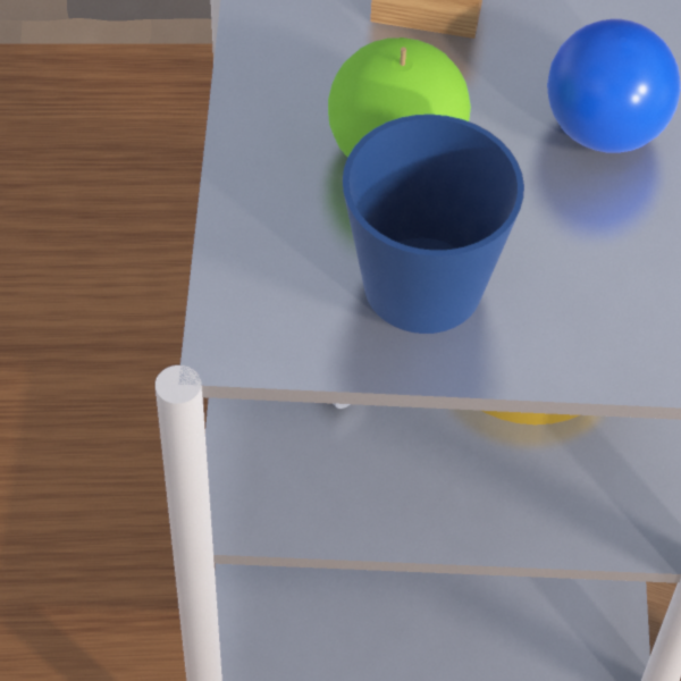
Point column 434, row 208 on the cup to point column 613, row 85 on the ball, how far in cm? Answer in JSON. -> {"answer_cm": 10.6}
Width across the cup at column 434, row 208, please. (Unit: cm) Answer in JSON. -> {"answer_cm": 7.7}
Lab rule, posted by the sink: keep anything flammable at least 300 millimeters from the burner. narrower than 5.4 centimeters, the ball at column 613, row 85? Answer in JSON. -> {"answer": false}
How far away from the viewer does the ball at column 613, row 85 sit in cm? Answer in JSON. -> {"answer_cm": 90.7}
